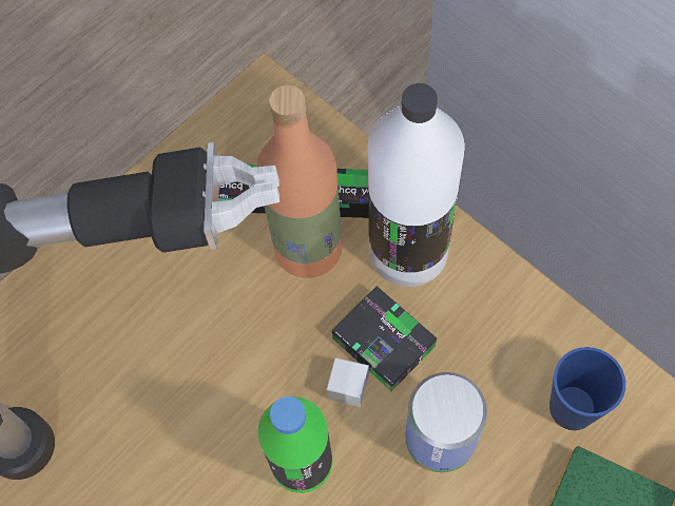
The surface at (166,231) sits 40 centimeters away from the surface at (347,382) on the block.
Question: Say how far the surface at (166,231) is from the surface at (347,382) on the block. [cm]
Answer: 40 cm

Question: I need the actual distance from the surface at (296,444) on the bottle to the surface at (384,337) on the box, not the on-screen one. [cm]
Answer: 25.9 cm

